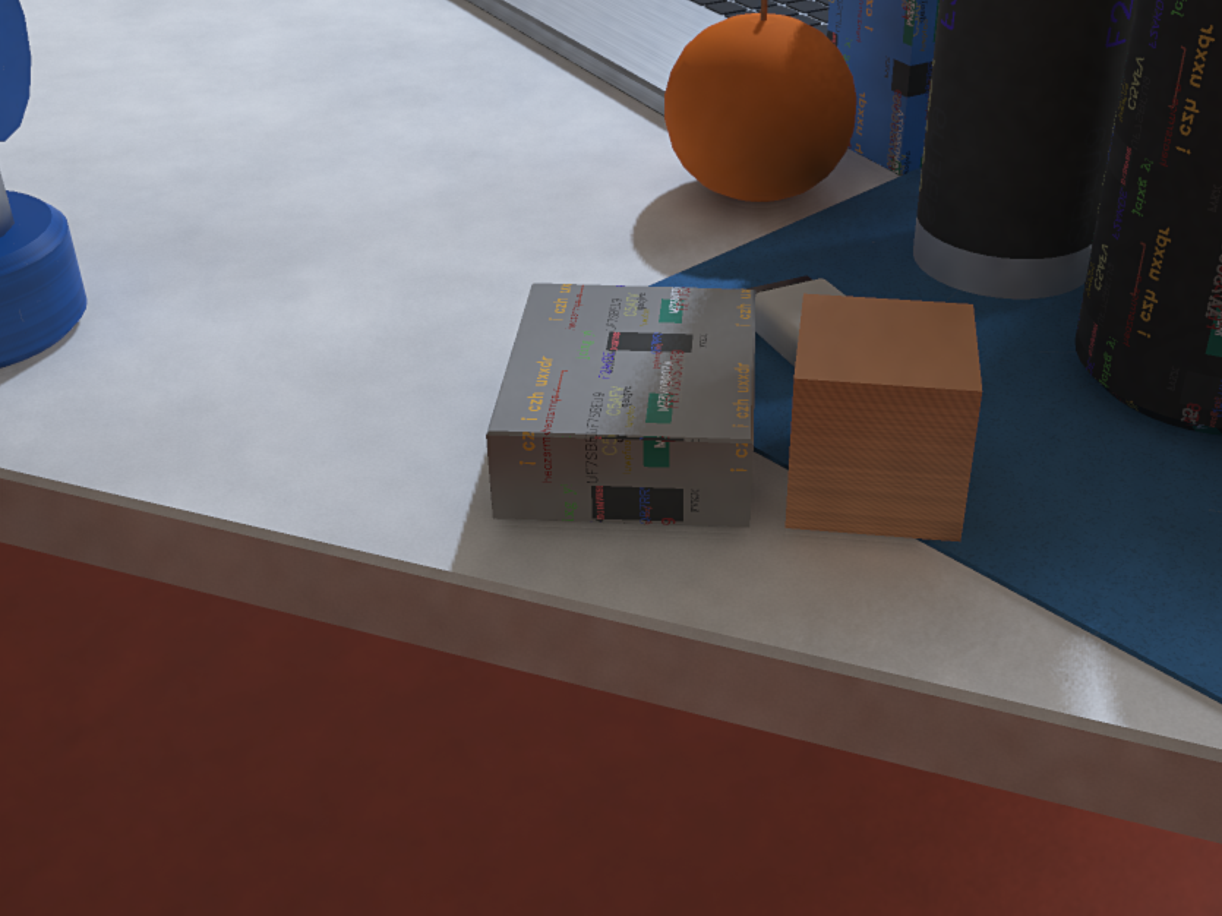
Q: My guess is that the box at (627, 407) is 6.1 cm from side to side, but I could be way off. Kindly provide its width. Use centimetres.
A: 6.7 centimetres
